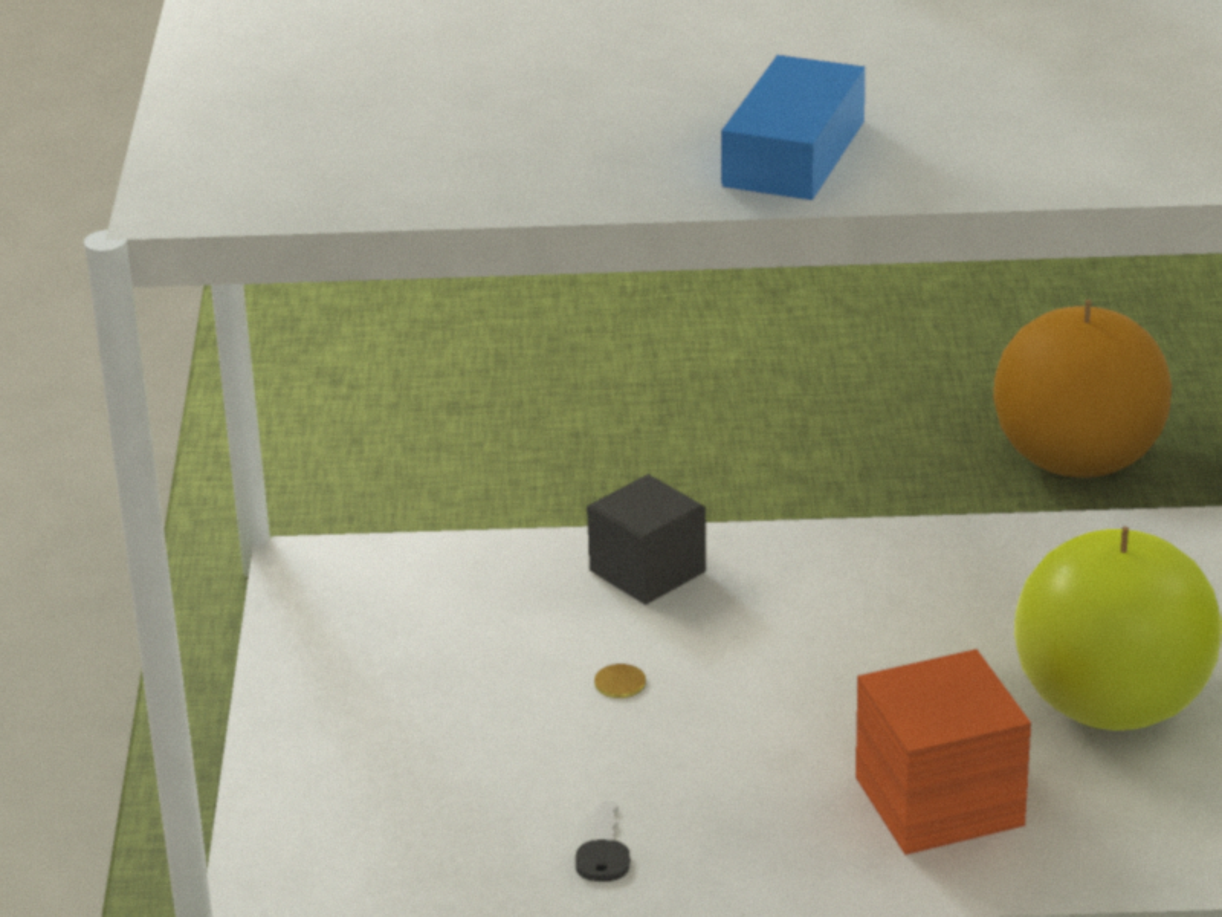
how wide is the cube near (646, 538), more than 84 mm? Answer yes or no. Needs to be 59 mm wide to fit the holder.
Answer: No.
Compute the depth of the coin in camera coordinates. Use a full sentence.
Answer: The coin is at a depth of 1183 mm.
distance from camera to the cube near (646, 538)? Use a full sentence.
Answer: The cube near (646, 538) has a depth from the camera of 1210 mm.
